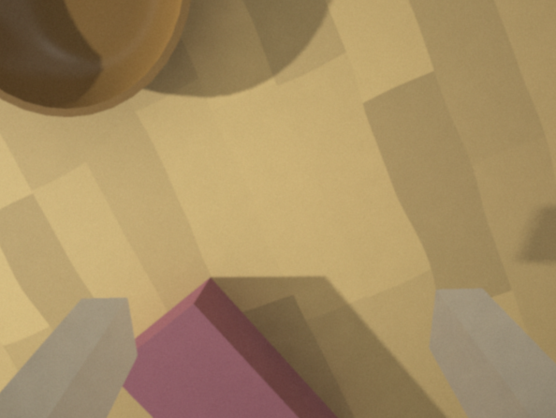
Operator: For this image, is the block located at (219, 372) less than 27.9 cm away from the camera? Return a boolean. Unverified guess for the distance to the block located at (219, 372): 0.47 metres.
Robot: True
